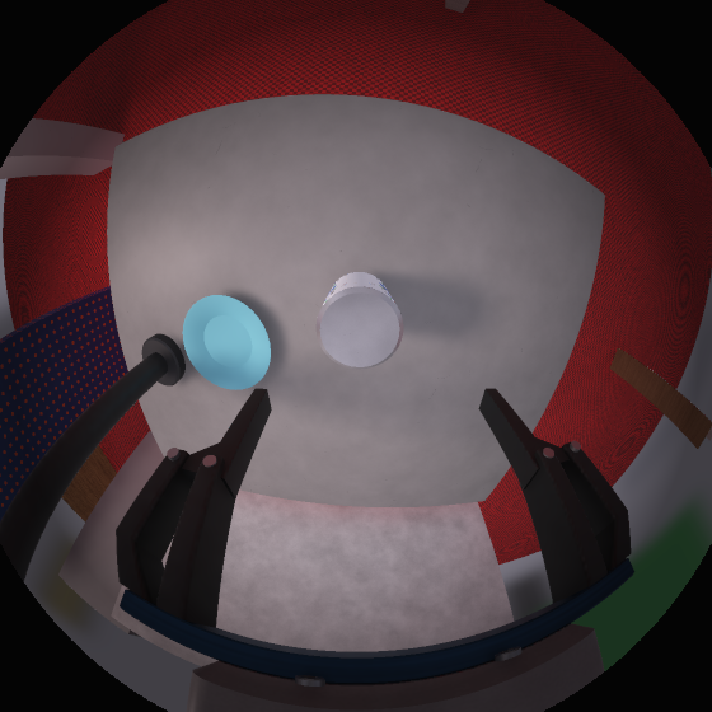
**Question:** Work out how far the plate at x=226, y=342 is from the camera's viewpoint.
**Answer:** 32.4 centimetres.

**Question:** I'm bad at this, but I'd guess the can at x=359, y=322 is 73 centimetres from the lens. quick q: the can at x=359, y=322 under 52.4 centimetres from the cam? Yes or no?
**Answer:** Yes.

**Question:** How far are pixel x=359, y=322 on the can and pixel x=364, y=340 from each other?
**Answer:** 1.6 centimetres.

